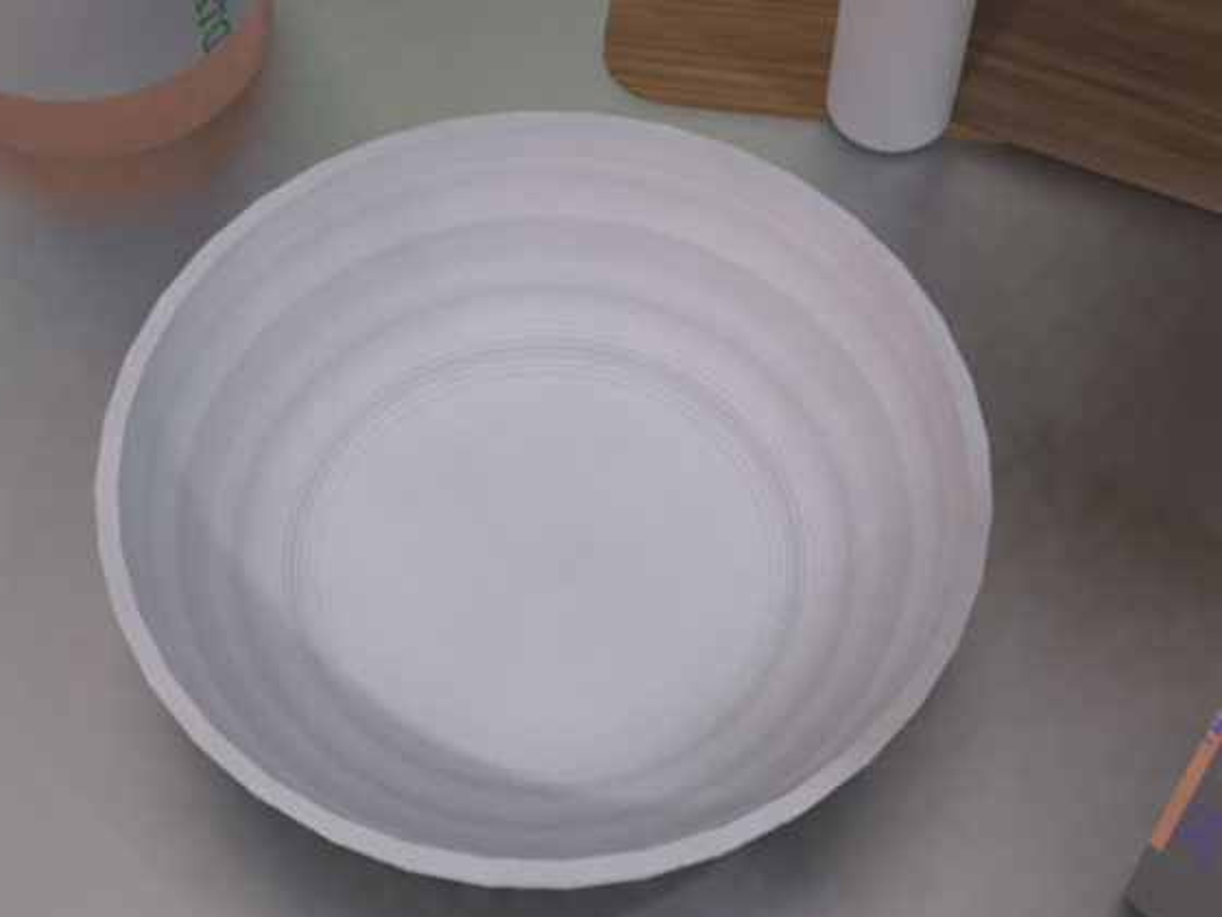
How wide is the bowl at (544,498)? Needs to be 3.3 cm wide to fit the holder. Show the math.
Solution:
Distance ≈ 34.4 cm
Opposite edges: (97, 499), (989, 499)
Apparent size = 989 − 97 = 892 px
Focal length ≈ 2510 px
Real size = distance × apparent size / focal length = 34.4 × 892 / 2510 = 12.2 cm
